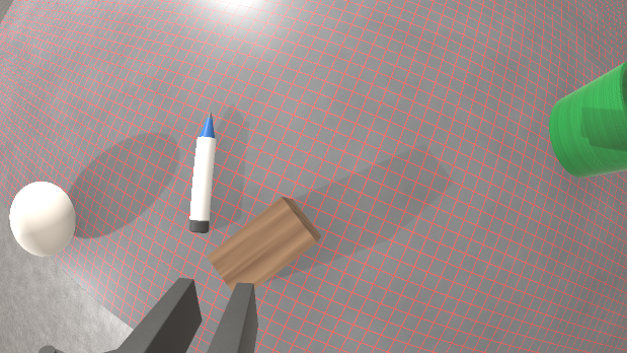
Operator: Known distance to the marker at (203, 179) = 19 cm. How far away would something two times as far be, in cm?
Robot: 38
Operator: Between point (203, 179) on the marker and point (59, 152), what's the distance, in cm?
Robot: 17.1
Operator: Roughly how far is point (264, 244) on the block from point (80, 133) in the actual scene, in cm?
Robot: 20.6
